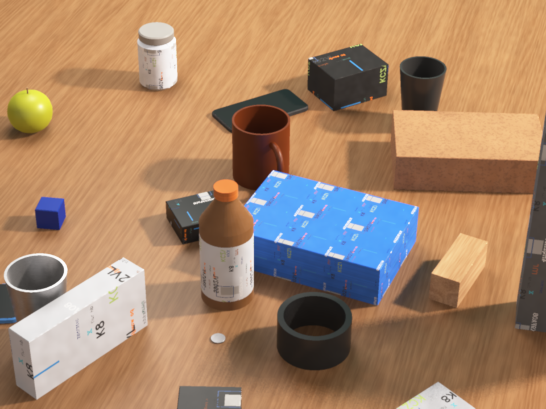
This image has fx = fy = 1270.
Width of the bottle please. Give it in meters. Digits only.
0.07
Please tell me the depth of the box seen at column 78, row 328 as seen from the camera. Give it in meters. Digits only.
1.5
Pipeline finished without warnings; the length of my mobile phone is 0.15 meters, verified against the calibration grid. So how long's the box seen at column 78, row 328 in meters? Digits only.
0.19
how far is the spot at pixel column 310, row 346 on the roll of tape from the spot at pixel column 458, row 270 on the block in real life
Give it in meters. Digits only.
0.24
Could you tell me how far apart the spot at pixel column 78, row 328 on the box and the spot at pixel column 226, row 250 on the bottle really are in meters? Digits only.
0.21
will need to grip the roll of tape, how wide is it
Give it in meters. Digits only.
0.09
